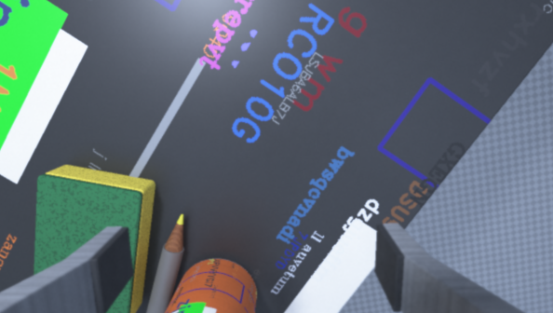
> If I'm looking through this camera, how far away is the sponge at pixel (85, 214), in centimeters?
27.4
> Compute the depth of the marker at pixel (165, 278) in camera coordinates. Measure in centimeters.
30.2
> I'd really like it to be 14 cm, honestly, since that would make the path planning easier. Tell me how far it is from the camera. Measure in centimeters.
30.2
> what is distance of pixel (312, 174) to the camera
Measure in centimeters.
29.6
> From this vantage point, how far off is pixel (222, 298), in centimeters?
26.1
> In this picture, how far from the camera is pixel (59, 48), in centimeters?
27.9
